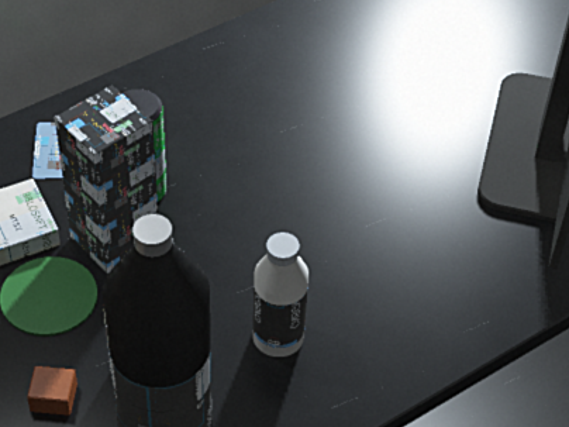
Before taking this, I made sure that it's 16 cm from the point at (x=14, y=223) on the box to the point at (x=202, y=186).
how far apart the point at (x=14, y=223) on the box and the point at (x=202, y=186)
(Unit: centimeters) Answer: 16 centimetres
